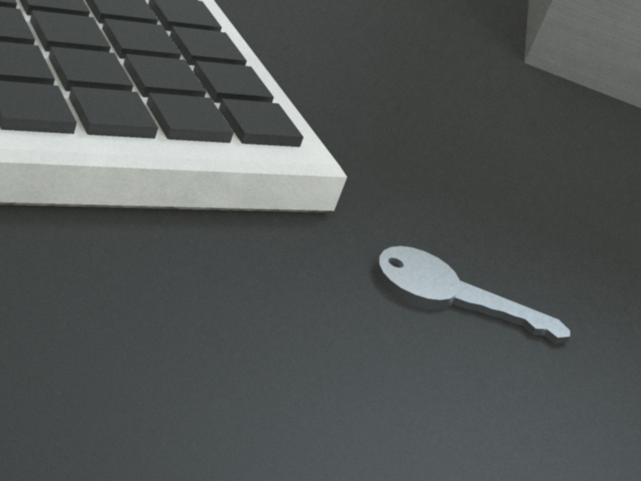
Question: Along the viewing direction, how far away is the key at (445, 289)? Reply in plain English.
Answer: The key at (445, 289) has a depth from the camera of 27.2 centimeters.

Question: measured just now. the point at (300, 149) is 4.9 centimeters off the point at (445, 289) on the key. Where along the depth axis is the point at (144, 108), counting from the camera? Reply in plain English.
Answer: The point at (144, 108) has a depth from the camera of 26.6 centimeters.

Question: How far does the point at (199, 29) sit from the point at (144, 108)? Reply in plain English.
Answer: Taking depth into account, the point at (144, 108) and the point at (199, 29) are 5.8 centimeters apart.

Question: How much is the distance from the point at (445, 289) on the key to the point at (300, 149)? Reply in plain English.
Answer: The point at (445, 289) on the key and the point at (300, 149) are 4.9 centimeters apart.

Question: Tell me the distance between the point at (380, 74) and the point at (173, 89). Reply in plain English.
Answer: The Euclidean distance from the point at (380, 74) to the point at (173, 89) measures 10.9 centimeters.

